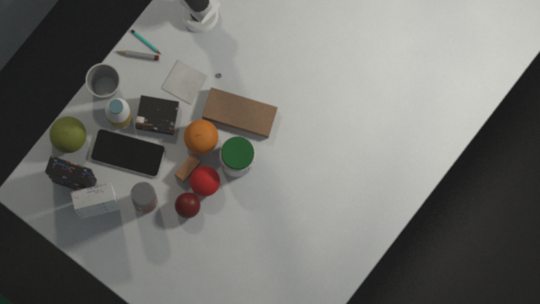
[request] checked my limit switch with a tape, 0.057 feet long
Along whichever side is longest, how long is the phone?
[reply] Approximately 0.5 feet.
